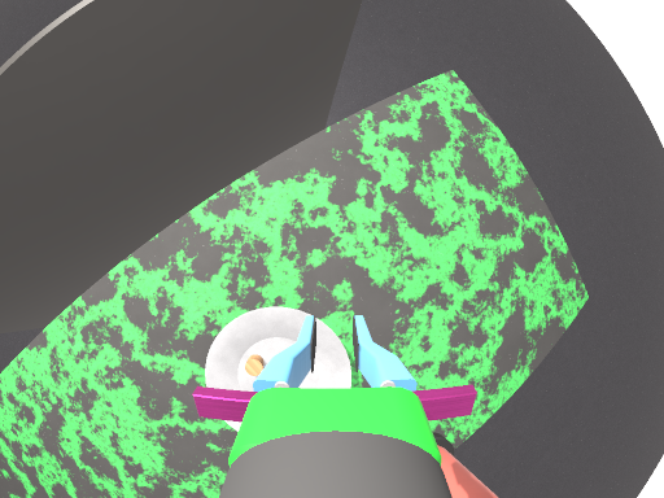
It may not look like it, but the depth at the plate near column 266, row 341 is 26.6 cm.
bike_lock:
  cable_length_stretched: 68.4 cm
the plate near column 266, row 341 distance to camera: 26.6 cm
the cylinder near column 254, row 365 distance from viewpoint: 24.4 cm
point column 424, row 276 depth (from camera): 29.9 cm
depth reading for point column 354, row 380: 27.6 cm
